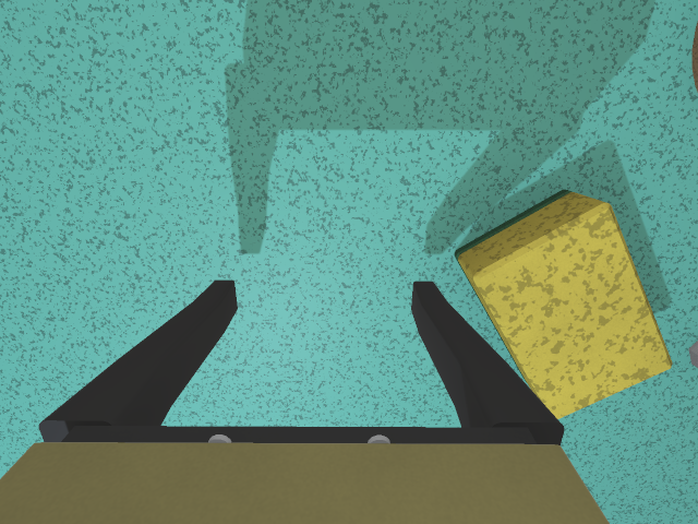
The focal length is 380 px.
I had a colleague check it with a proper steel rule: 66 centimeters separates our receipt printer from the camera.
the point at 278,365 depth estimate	21 centimeters
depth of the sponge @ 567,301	16 centimeters
